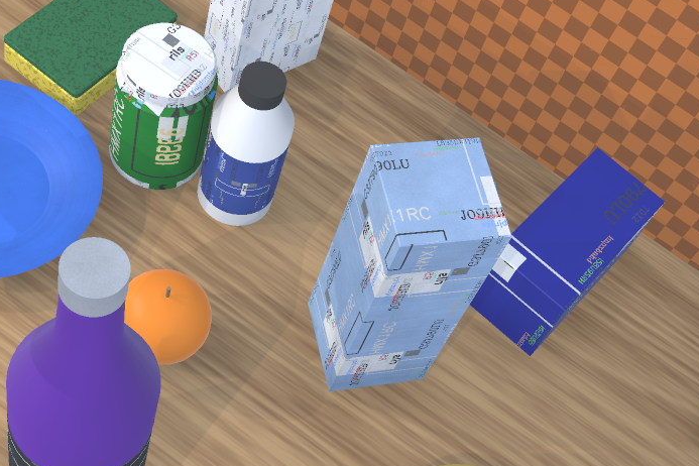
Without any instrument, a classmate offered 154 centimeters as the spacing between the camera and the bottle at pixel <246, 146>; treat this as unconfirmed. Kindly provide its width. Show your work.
Distance from the camera ≈ 85.1 cm
Endpoints: (208, 133), (286, 152)
Size in pixels = √((286 − 208)² + (152 − 133)²) = 80 px
Focal length ≈ 1260 px
Physical size = distance from the camera × size in pixels / focal length = 85.1 × 80 / 1260 = 5.4 cm
